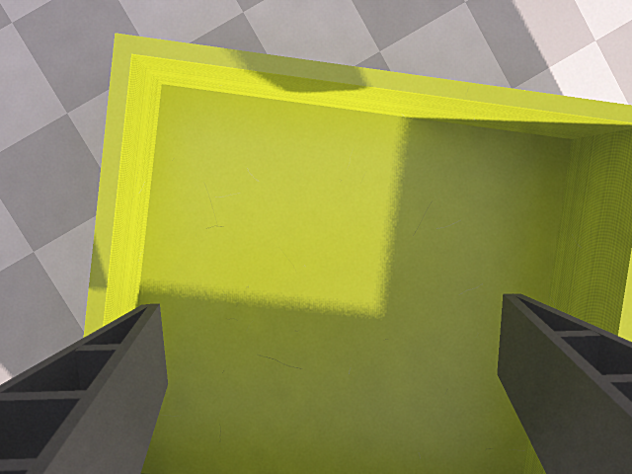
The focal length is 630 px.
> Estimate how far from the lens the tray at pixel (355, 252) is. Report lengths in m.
Around 0.179 m.
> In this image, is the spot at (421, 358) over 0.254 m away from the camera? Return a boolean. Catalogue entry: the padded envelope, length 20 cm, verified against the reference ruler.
False.
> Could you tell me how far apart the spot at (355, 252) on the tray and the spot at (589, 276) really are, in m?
Around 0.061 m.
